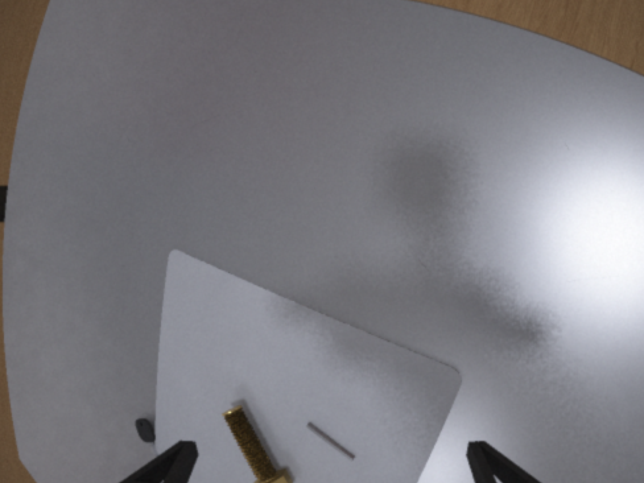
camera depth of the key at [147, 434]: 0.33 m.
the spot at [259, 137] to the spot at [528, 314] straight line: 0.18 m.
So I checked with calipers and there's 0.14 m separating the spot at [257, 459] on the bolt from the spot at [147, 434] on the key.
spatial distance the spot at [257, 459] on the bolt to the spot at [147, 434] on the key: 0.14 m.
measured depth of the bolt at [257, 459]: 0.25 m.
